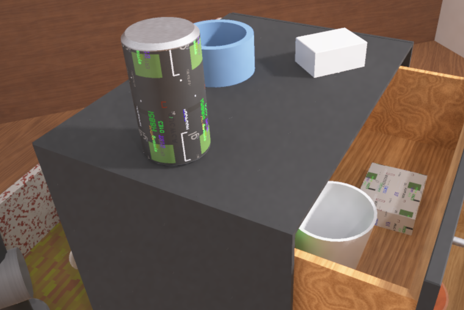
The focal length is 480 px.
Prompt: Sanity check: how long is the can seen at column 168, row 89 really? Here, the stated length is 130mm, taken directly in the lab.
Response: 130mm

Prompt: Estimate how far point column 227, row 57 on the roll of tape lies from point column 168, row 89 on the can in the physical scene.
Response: 169mm

